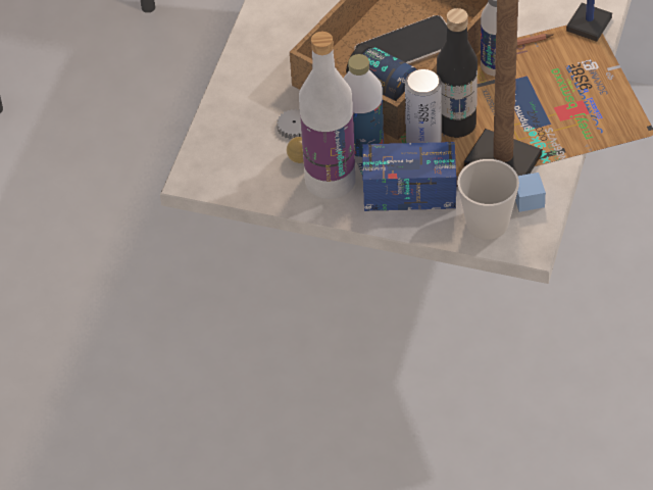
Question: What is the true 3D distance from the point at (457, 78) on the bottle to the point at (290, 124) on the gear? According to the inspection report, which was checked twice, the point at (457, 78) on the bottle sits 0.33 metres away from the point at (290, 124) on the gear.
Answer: 0.33 metres

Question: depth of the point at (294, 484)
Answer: 4.51 metres

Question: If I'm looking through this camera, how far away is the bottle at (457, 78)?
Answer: 3.99 metres

